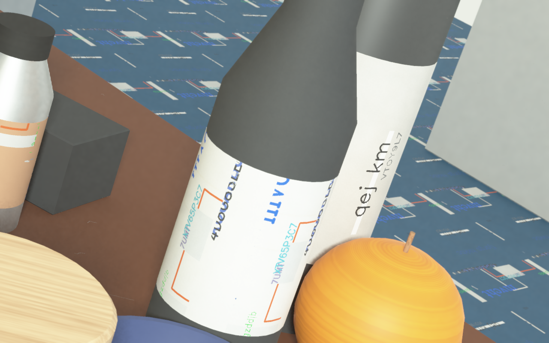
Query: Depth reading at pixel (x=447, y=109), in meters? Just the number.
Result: 3.791
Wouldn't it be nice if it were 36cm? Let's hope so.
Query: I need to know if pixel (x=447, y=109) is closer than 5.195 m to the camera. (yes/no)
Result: Yes.
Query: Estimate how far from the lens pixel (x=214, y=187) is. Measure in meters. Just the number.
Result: 0.586
